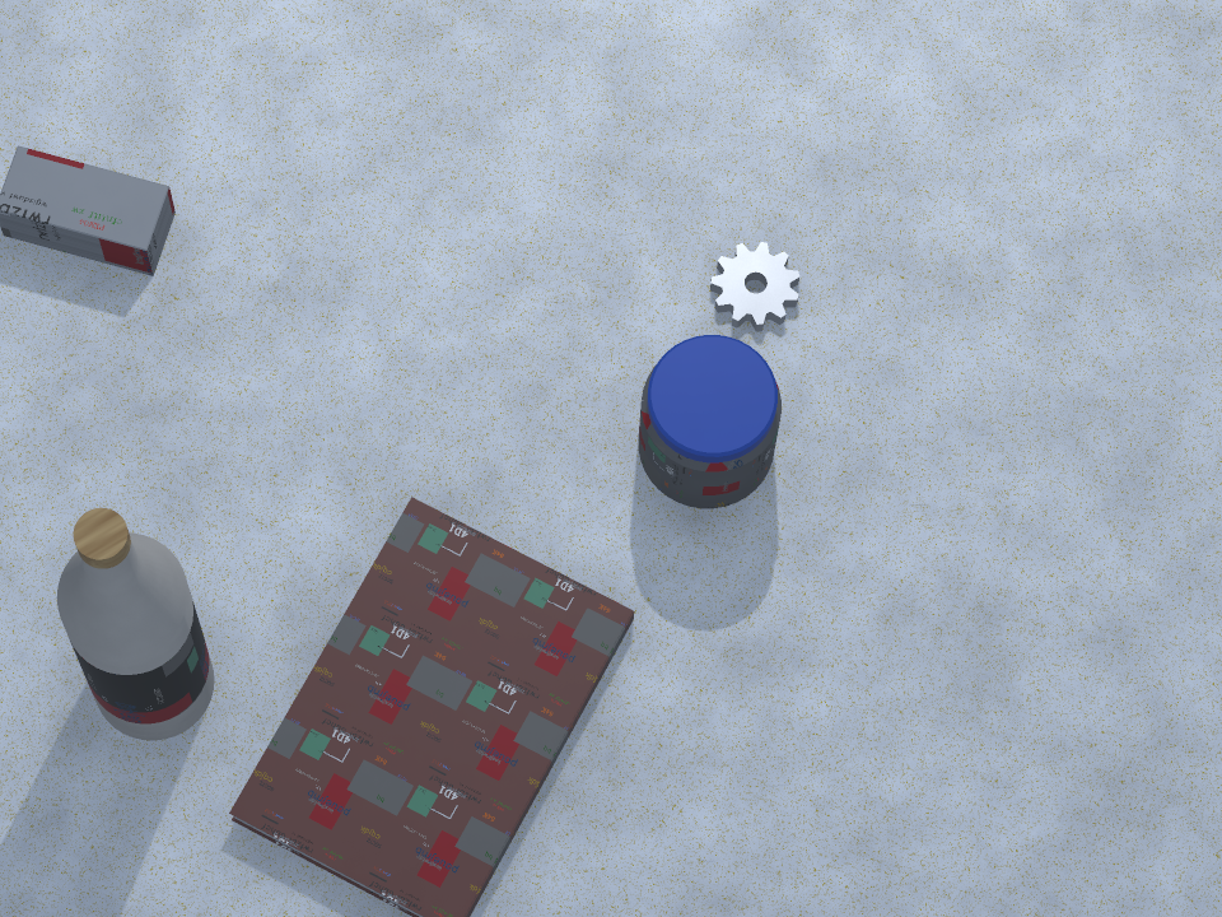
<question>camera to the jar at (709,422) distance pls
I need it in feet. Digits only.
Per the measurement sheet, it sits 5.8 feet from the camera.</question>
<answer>5.8</answer>
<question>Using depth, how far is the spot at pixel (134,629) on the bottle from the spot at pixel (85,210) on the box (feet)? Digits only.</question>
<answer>0.9</answer>
